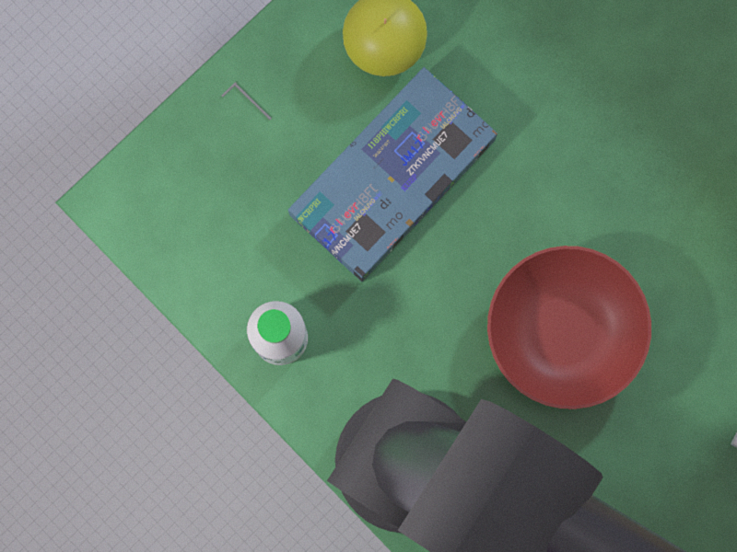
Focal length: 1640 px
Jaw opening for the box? I'd estimate 0.1 m.
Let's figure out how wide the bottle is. Approximately 0.05 m.
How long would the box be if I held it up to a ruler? Around 0.19 m long.
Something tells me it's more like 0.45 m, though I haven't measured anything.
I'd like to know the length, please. Probably 0.19 m.
